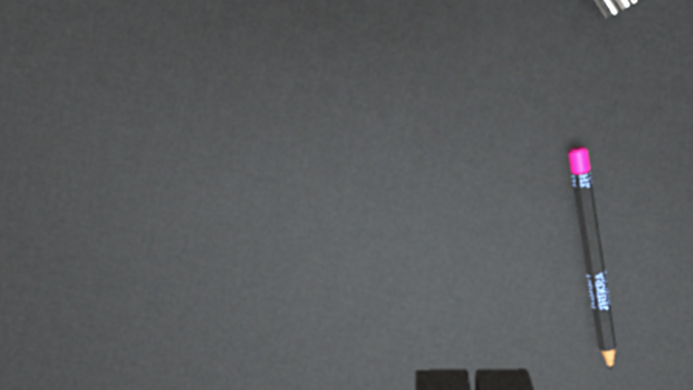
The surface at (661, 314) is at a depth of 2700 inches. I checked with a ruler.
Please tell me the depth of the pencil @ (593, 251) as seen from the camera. roughly 13.4 inches
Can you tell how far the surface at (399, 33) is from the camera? roughly 13.1 inches
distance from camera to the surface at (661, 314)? 2700 inches can't be right. It looks like about 14 inches.
